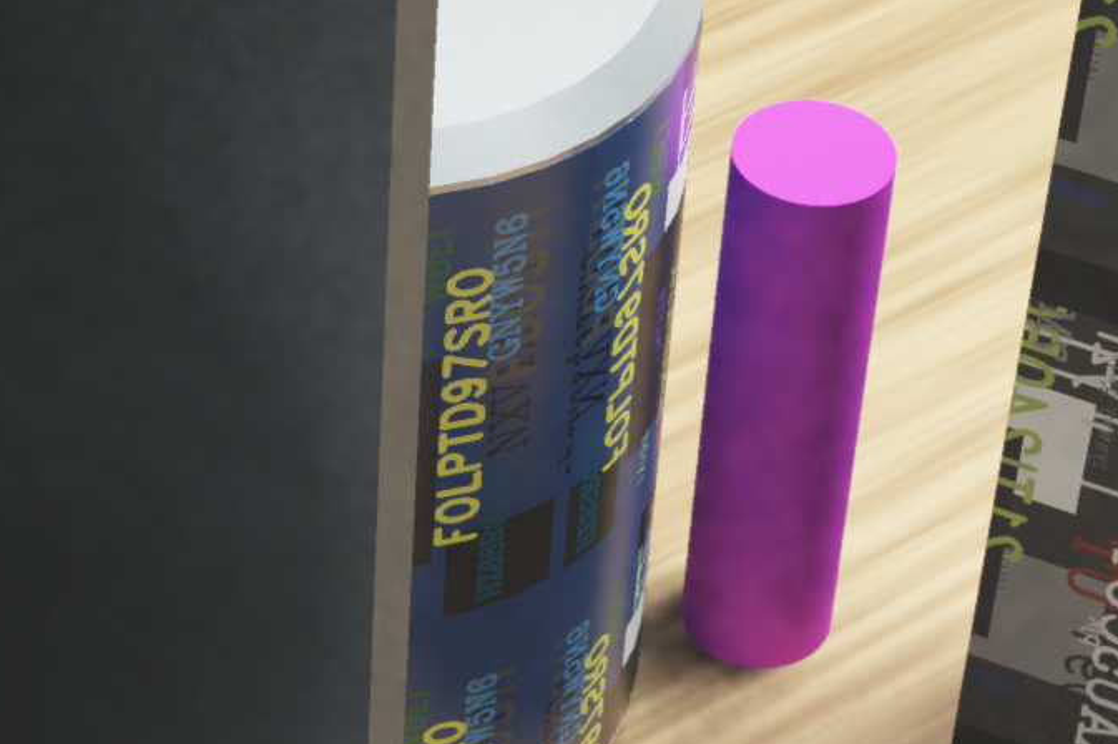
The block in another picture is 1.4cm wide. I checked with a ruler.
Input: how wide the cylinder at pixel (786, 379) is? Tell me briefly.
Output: 1.8cm, roughly.
